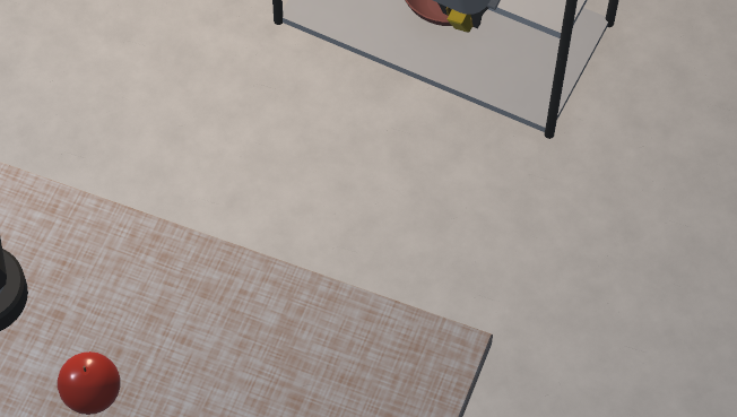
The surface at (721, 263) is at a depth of 3.15 meters.
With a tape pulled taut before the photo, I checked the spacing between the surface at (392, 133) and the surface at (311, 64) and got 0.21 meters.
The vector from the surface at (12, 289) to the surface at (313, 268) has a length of 1.11 meters.
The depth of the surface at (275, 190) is 3.3 meters.
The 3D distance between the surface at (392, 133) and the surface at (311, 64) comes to 0.21 meters.
